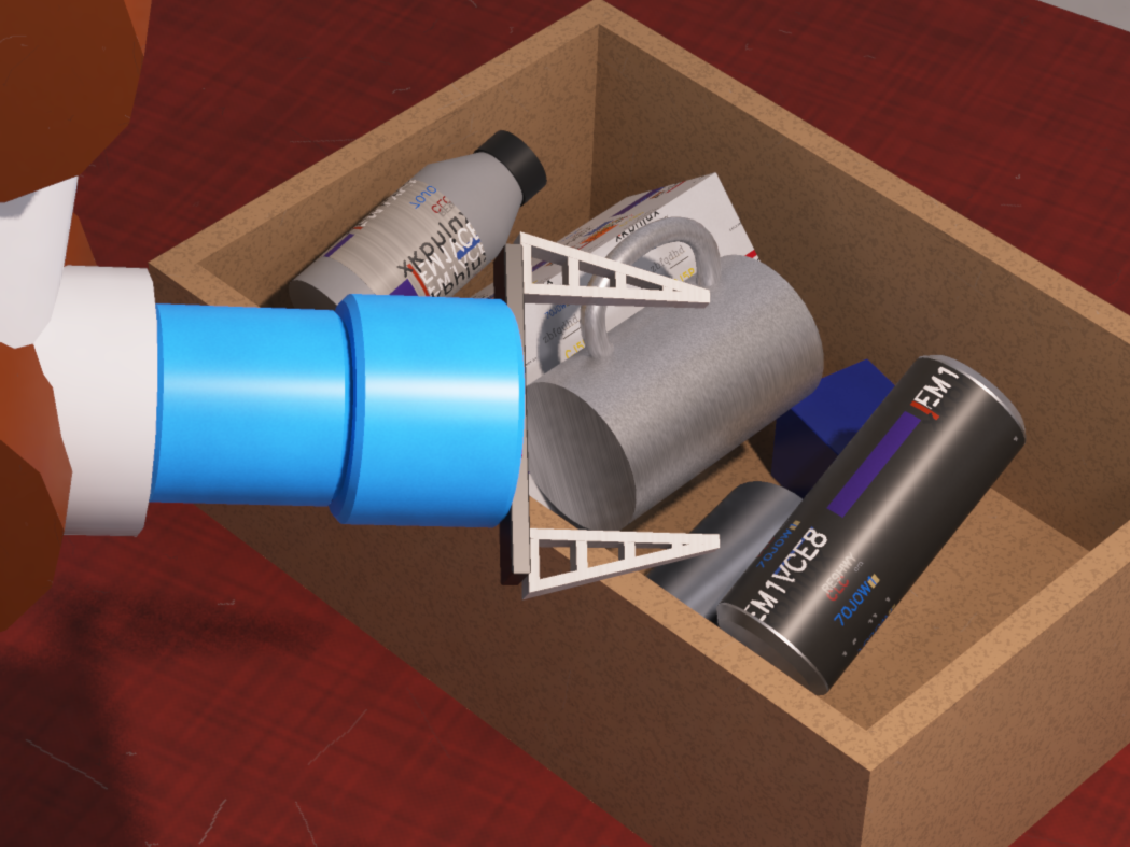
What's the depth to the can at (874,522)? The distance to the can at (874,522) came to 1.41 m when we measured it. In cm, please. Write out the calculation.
Distance ≈ 141.0 cm (as stated)
There's nothing to calculate: the depth is 141.0 cm.
